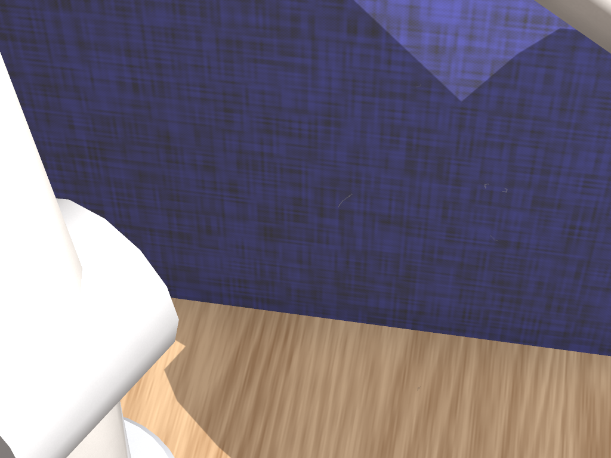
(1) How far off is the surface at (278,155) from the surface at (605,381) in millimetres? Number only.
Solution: 272
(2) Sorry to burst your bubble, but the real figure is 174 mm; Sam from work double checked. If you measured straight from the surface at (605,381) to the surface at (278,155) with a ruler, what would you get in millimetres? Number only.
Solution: 174
